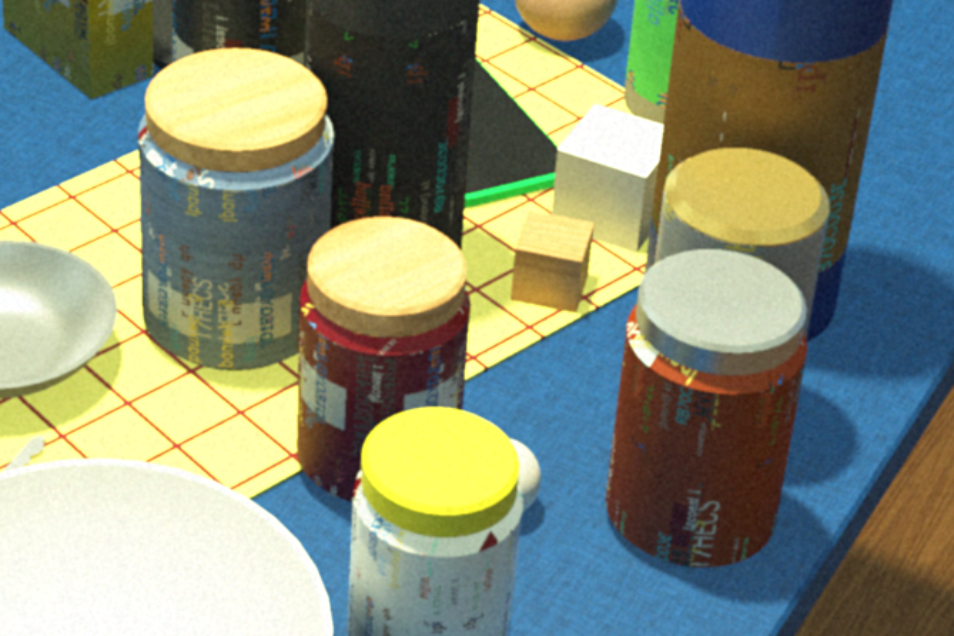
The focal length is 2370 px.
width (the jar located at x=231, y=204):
3 inches.
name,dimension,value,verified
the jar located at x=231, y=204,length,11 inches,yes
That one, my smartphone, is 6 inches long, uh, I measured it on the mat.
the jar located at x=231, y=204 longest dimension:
11 inches.
